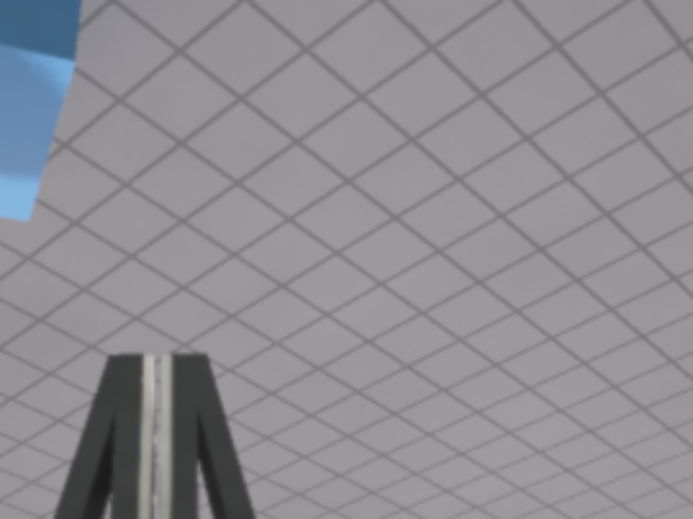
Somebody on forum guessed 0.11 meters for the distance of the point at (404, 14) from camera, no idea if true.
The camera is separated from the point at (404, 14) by 0.148 meters.
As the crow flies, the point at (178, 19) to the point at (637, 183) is 0.093 meters.
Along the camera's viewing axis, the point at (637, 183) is 0.187 meters out.
